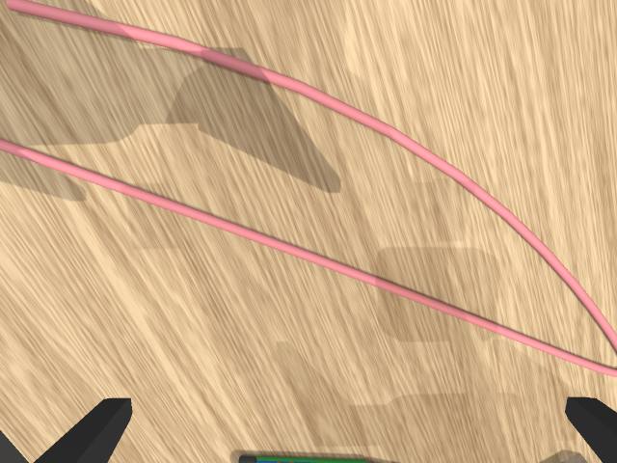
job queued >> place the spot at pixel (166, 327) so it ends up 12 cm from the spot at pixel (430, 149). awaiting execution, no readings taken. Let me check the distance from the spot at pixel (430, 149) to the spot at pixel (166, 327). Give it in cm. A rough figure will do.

16 cm.

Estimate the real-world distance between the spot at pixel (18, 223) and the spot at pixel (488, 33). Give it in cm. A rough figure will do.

23 cm.

